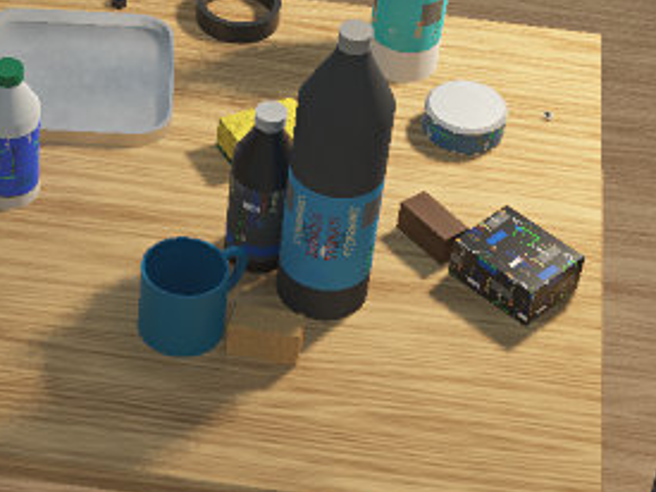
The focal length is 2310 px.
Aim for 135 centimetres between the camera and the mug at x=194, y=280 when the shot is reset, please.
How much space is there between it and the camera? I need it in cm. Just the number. 218
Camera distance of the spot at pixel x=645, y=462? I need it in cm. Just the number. 335
